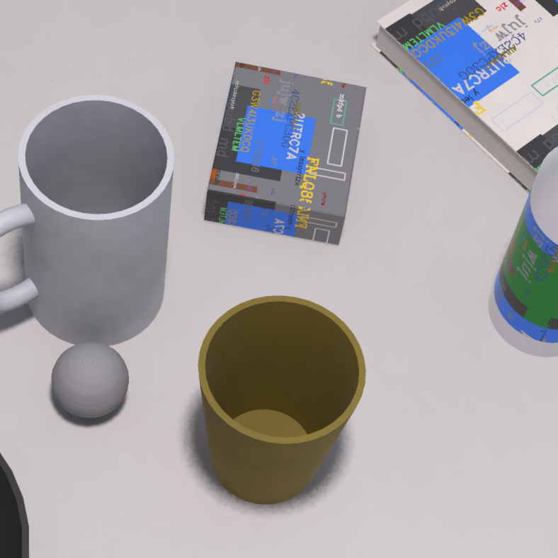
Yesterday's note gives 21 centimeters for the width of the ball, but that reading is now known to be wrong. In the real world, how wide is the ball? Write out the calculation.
Distance ≈ 76.3 cm
Opposite edges: (52, 379), (128, 379)
Size in the image = 128 − 52 = 76 px
Focal length ≈ 1660 px
Real size = distance × size in the image ÷ focal length = 76.3 × 76 ÷ 1660 = 3.5 cm
